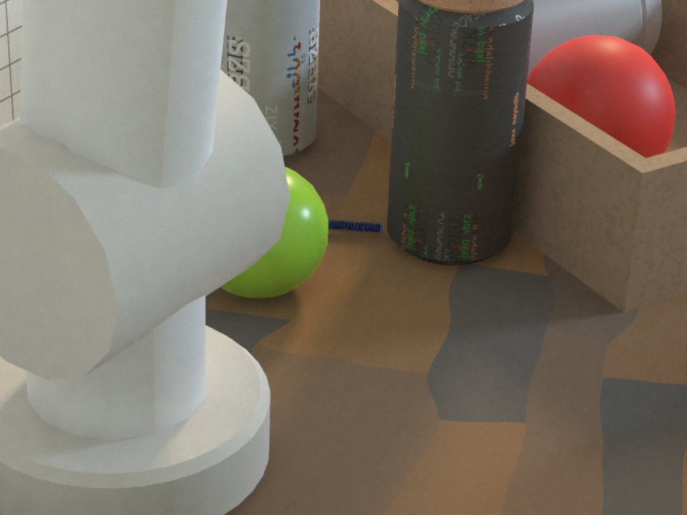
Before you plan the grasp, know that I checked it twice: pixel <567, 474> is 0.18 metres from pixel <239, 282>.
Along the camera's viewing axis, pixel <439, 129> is 0.852 metres out.
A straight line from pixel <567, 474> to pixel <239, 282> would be 0.18 metres long.
